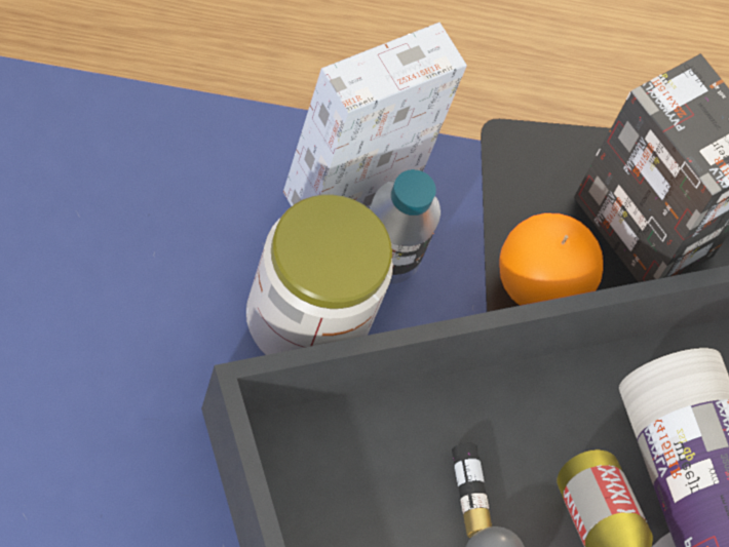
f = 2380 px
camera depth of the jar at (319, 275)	1.61m.
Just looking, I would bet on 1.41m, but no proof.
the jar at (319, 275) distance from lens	1.61m.
